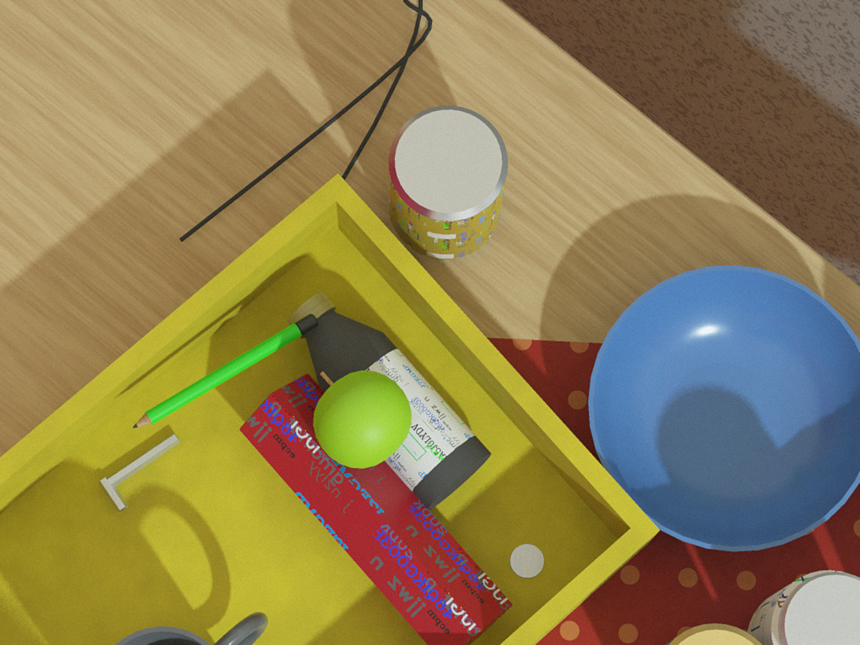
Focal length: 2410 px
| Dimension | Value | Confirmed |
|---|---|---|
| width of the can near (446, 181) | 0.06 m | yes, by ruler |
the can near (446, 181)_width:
0.06 m
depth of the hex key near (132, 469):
1.29 m
